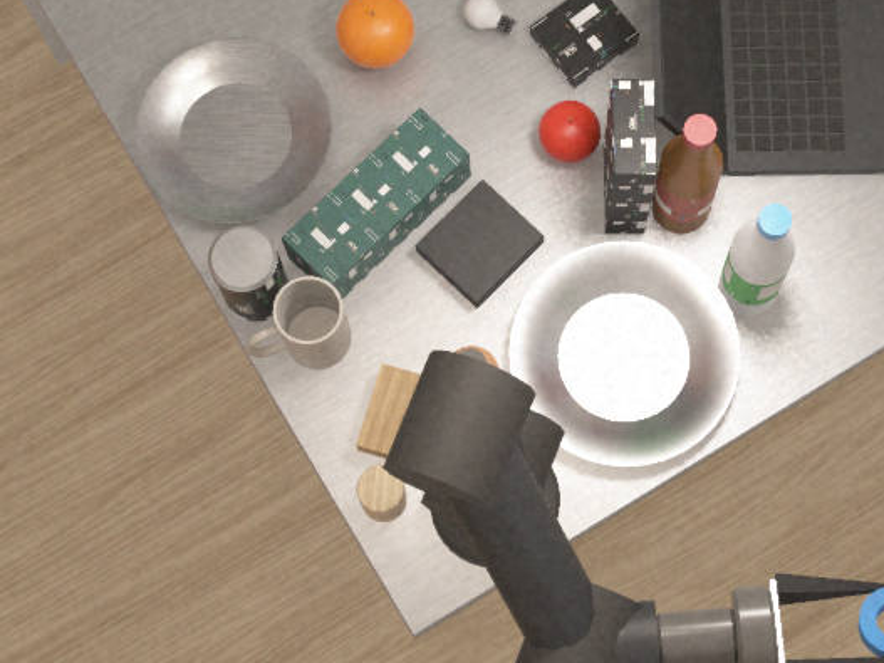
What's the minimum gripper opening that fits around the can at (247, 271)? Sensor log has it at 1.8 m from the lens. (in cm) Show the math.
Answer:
Distance from the camera ≈ 180.0 cm (given)
Opposite edges: (220, 288), (279, 258)
Span in the image = √((279 - 220)² + (288 - 258)²) = 66 px
Focal length ≈ 2090 px
Real span = distance from the camera · span in the image / focal length = 180.0 · 66 / 2090 = 5.7 cm
